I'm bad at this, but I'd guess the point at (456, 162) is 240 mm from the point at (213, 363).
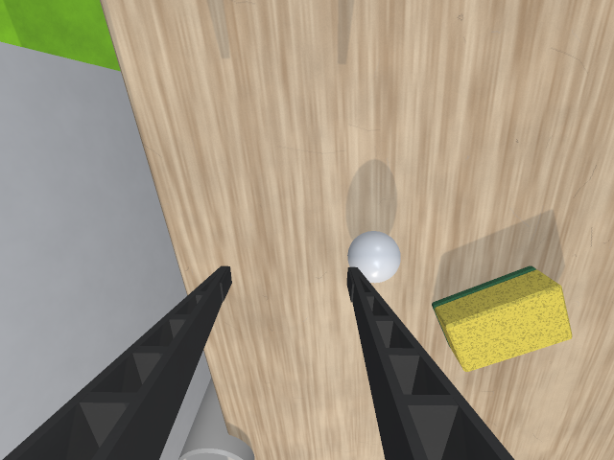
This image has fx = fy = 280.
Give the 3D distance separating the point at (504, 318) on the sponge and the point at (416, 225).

Approx. 99 mm.

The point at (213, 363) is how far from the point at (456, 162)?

Approx. 293 mm.

